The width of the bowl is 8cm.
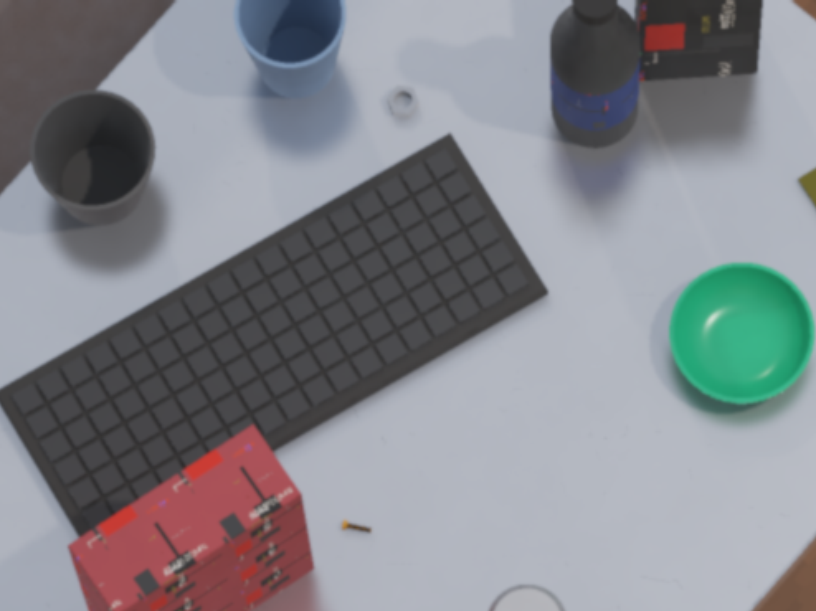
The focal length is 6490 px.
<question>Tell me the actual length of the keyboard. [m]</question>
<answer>0.29 m</answer>
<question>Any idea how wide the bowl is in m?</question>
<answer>0.08 m</answer>
